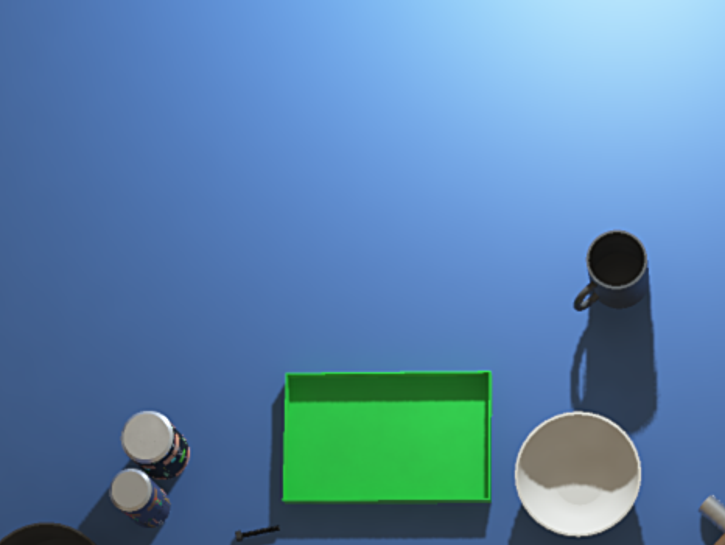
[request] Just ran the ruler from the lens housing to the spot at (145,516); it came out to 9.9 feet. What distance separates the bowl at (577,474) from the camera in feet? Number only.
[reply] 10
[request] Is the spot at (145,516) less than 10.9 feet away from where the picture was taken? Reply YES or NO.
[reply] YES.
